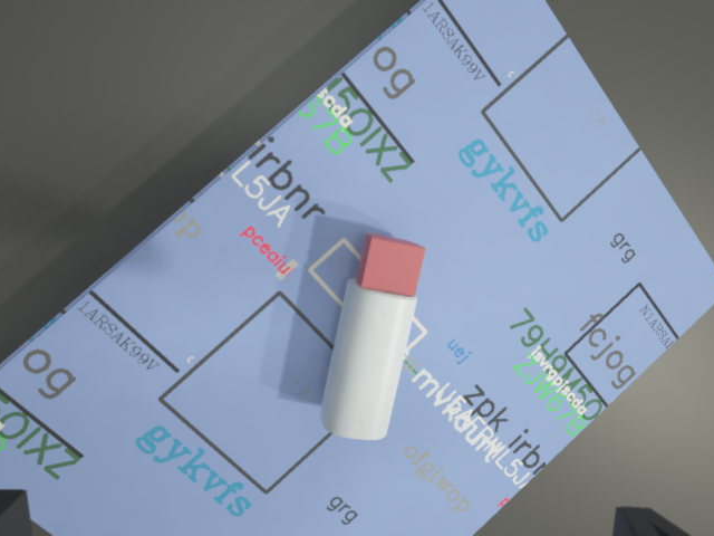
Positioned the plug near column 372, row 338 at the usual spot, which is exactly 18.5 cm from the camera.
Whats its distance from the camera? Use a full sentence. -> Seen from the camera, the plug near column 372, row 338 lies at a depth of 18.5 cm.
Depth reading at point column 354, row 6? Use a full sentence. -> The range from the camera to point column 354, row 6 is 21 cm.
